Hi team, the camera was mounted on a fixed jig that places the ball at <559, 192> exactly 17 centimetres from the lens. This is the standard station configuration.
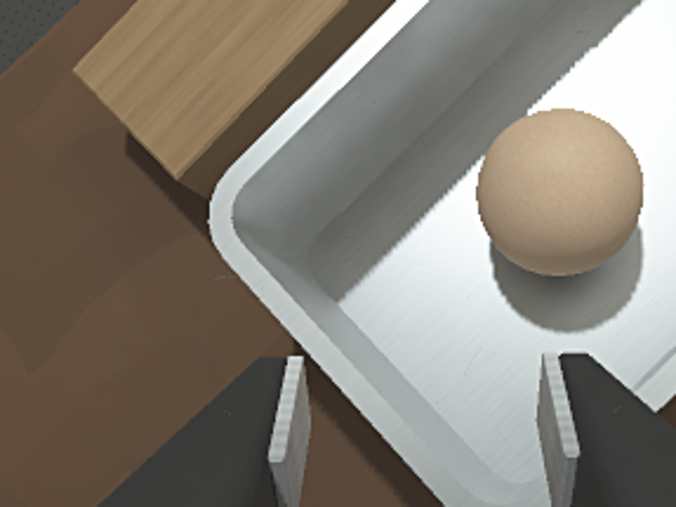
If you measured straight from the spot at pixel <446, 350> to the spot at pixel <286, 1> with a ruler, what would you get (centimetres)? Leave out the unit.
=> 10.1
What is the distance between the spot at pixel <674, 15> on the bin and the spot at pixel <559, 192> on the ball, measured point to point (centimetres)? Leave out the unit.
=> 7.8
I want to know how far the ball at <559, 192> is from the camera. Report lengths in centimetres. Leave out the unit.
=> 17
